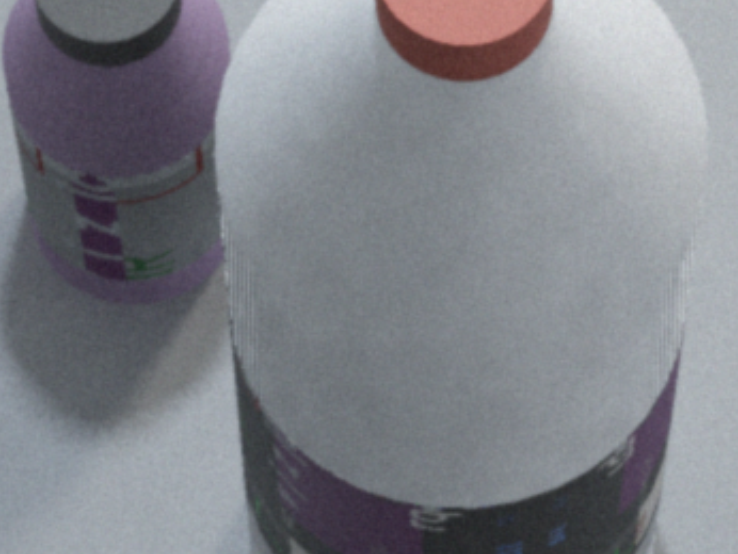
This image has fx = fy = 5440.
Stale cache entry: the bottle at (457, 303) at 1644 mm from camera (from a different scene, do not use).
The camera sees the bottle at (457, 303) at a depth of 945 mm.
